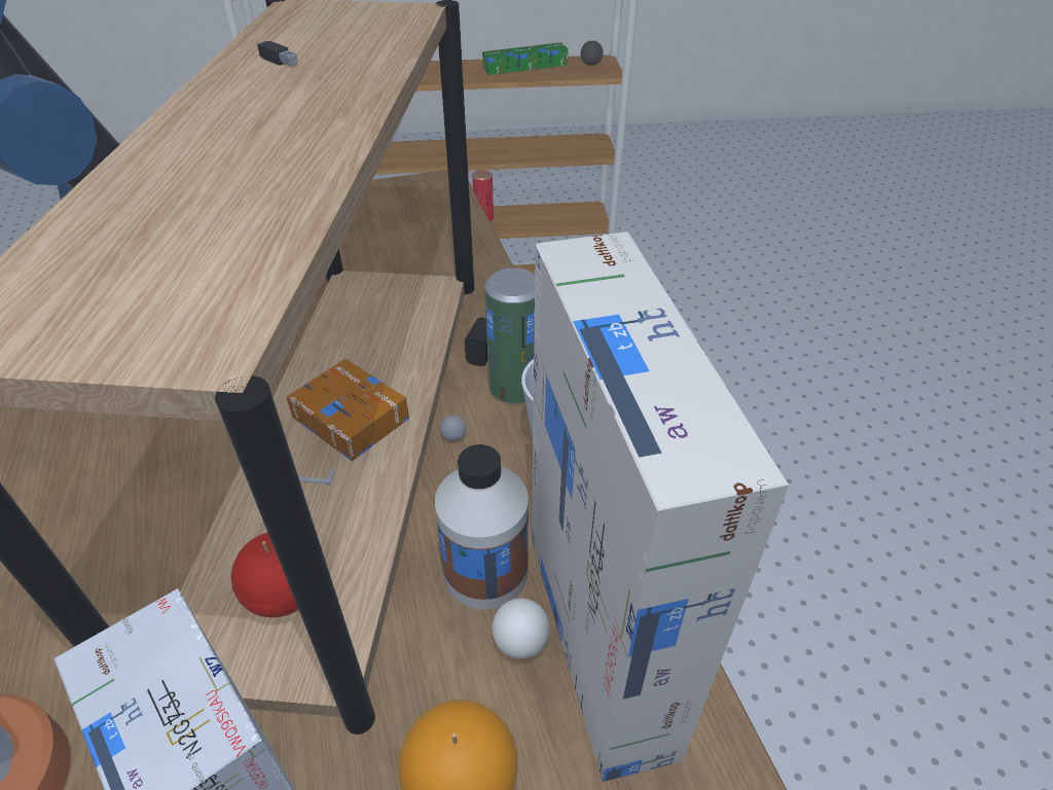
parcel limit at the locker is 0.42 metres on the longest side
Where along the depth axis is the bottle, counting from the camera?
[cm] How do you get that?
True size ~ 6.5 cm
Edge pixels: (438, 527), (528, 527)
Size in the image = 528 - 438 = 90 px
Focal length ~ 740 px
Distance = focal length * true size / size in the image = 740 * 6.5 / 90 = 53.4 cm
